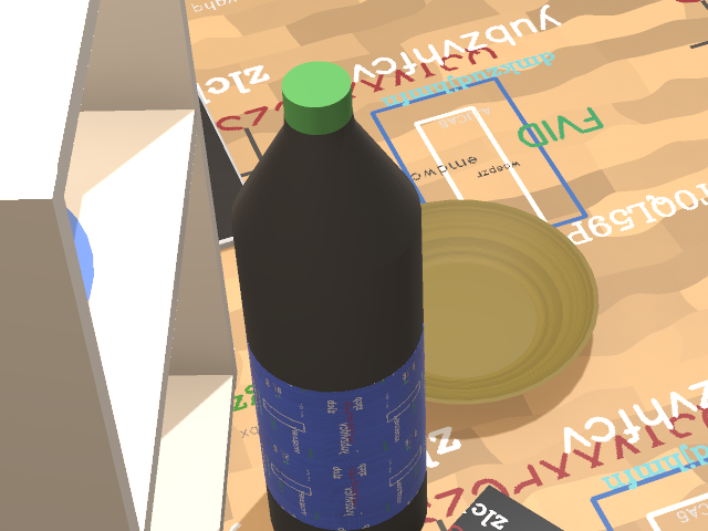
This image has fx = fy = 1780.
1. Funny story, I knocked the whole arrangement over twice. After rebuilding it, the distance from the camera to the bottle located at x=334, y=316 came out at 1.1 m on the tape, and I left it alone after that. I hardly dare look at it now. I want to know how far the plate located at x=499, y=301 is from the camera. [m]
1.476 m
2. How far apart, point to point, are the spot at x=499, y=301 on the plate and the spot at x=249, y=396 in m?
0.224 m
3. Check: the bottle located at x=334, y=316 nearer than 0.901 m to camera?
No
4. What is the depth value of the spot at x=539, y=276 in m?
1.484 m
